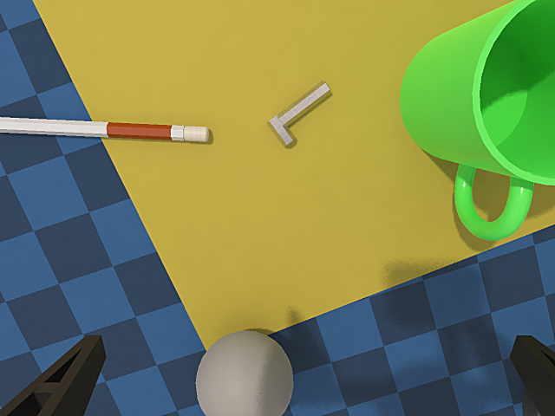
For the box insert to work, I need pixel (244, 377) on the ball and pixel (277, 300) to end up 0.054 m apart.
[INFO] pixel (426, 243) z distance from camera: 0.293 m
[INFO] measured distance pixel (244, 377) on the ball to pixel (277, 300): 0.064 m
